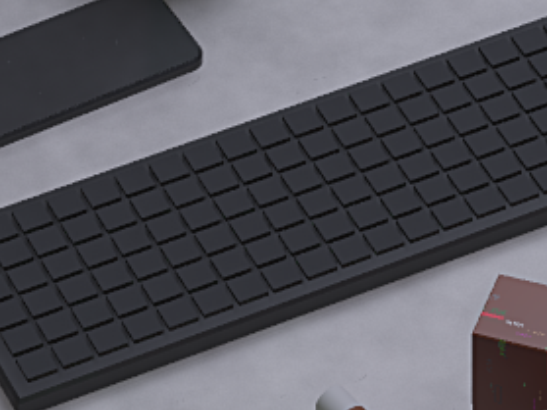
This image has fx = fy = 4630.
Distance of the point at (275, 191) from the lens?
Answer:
236 cm
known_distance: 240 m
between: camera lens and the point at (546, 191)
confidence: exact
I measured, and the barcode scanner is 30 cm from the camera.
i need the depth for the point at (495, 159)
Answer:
237 cm
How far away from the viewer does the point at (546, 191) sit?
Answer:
I think there's been a mix-up: it looks like 235 cm, not 240 m.
